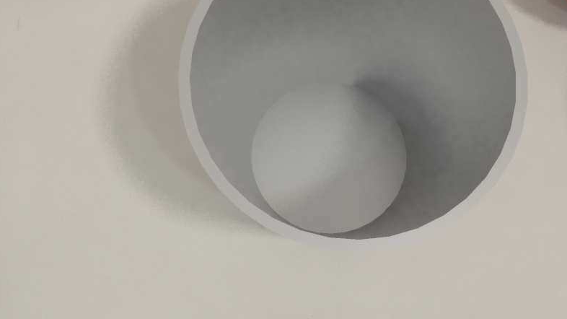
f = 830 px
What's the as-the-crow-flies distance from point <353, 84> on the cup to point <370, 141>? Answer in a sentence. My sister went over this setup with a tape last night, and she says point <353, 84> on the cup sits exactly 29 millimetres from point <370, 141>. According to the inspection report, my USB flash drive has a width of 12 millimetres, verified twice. The answer is 29 millimetres.
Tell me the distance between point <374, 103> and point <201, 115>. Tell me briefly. 135 millimetres
